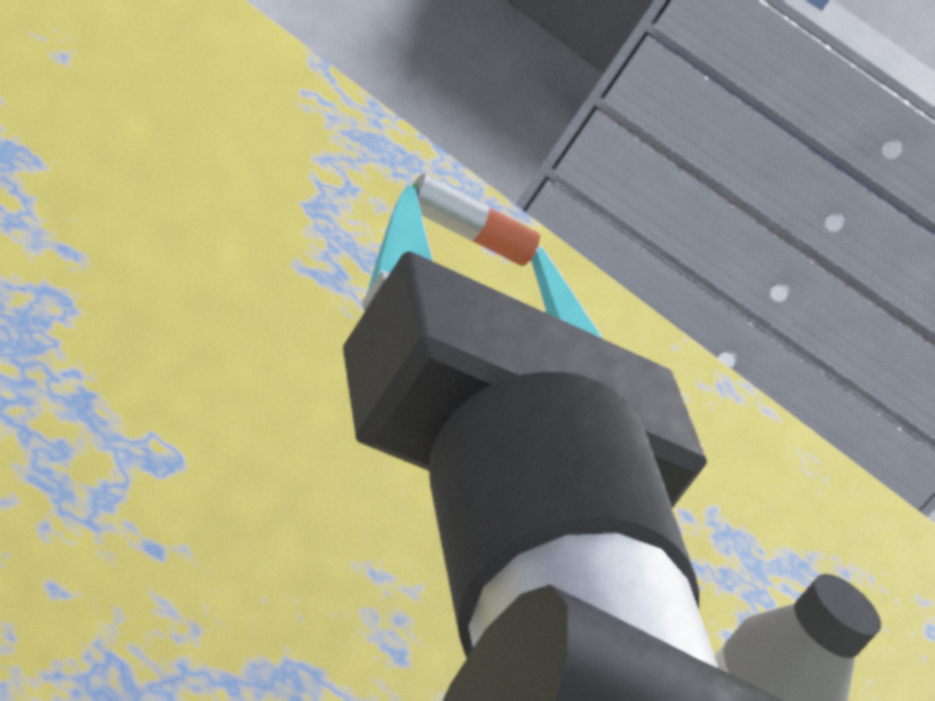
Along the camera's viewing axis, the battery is 72.5cm out.
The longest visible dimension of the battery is 5cm.
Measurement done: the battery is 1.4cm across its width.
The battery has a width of 1.4cm.
